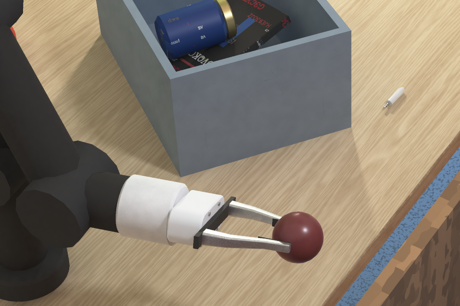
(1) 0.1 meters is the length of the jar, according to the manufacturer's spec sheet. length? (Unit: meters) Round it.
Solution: 0.1
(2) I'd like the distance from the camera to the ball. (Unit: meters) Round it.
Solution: 1.3
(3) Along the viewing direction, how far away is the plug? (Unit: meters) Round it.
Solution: 1.8
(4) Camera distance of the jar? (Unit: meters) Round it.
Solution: 1.7
